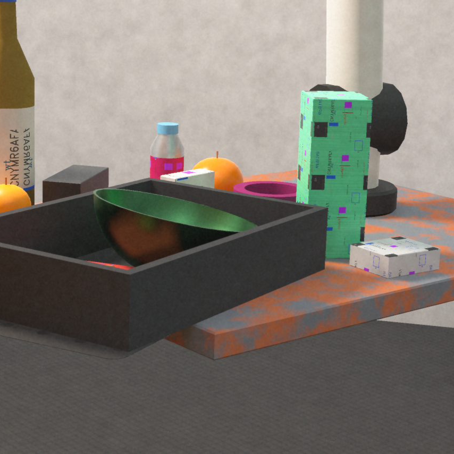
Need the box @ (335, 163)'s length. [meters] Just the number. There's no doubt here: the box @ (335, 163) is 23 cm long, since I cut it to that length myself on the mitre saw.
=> 0.23
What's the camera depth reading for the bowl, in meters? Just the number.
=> 1.5
